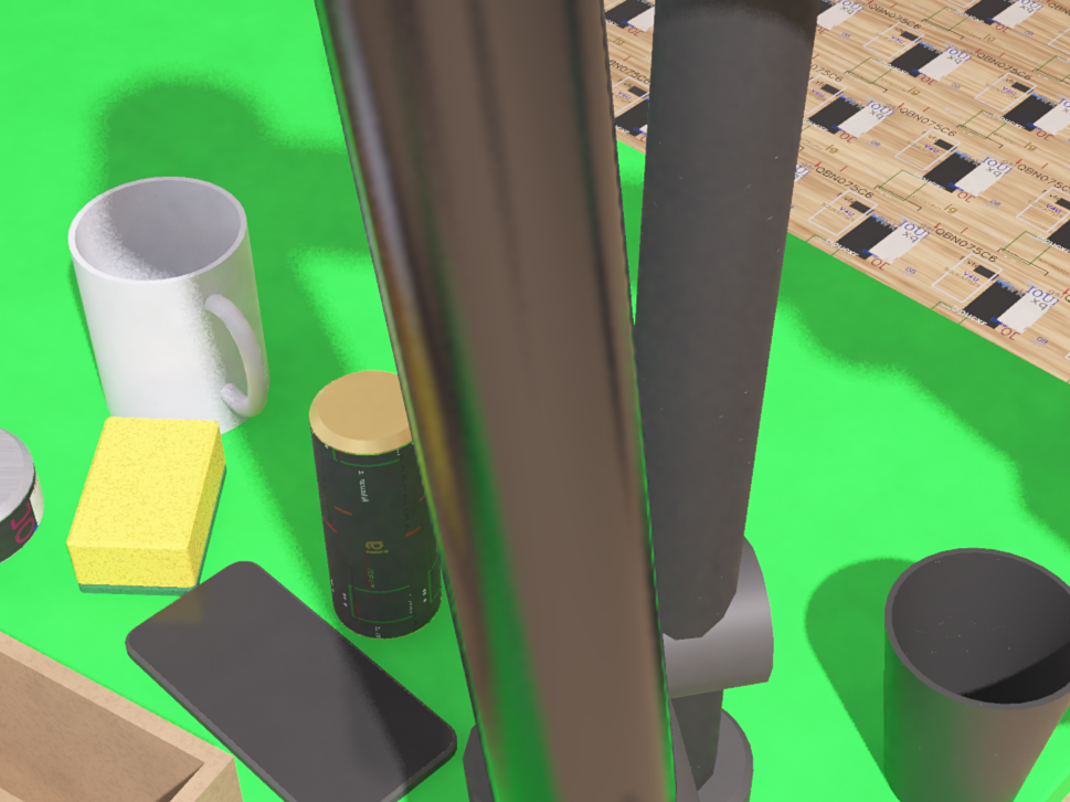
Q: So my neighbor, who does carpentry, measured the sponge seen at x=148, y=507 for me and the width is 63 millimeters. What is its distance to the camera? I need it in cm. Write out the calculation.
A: Physical span: about 6.3 cm, as given
Edge pixels: (82, 490), (213, 522)
Apparent span = sqrt((213 - 82)^2 + (522 - 490)^2) = 135 px
Focal length: about 1810 px
Depth = focal length * physical span / apparent span = 1810 * 6.3 / 135 = 84.5 cm
